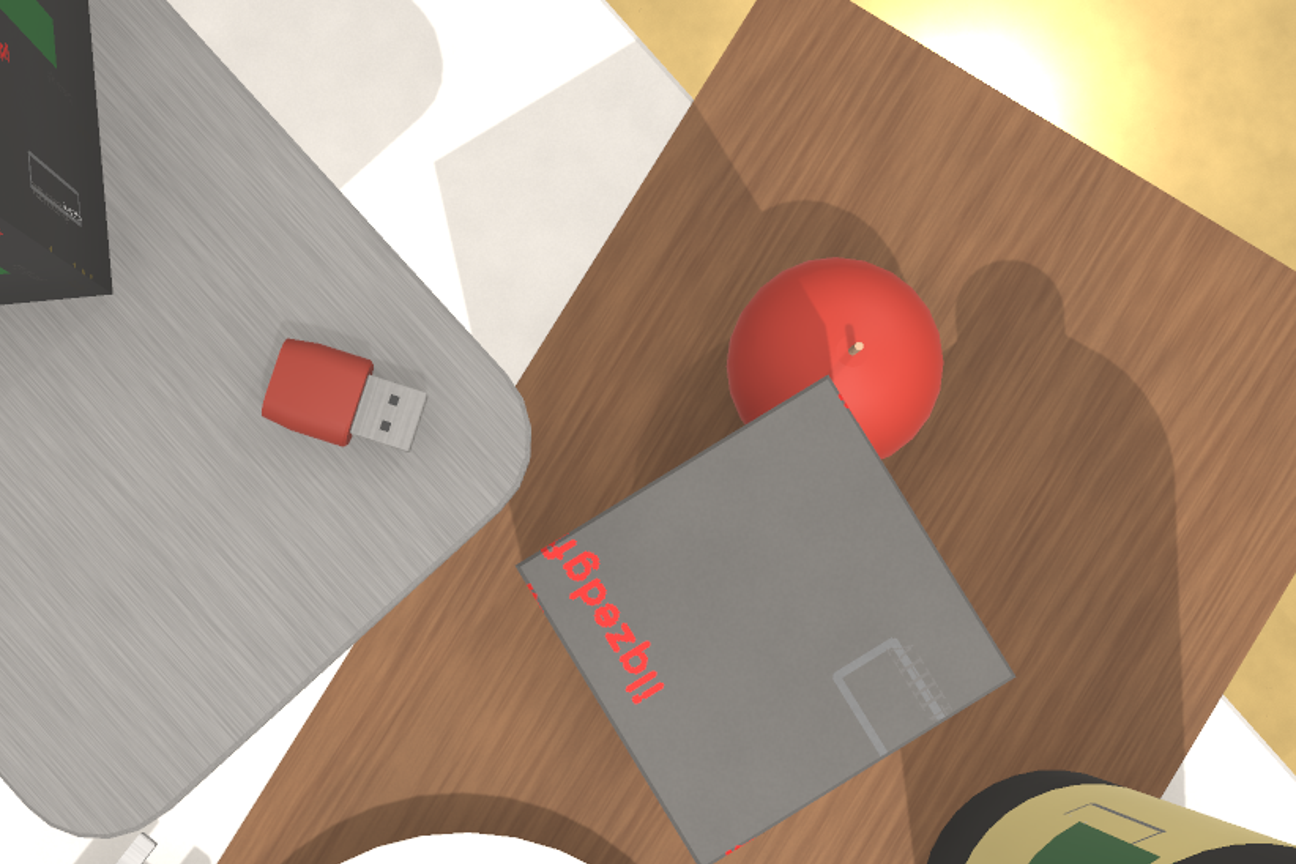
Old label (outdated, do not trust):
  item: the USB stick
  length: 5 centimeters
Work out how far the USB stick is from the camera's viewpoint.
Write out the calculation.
Real size ≈ 3.0 cm
Edges: (271, 376), (418, 423)
Apparent size = sqrt((418 - 271)^2 + (423 - 376)^2) = 154 px
Focal length ≈ 1660 px
Depth = focal length * real size / apparent size = 1660 * 3.0 / 154 = 32.3 cm
